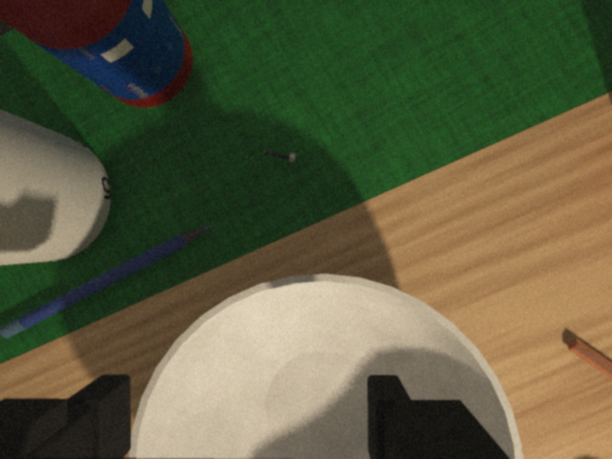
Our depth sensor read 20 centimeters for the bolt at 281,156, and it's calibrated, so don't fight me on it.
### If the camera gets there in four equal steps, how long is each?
5 centimeters

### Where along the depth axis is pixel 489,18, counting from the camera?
20.1 centimeters

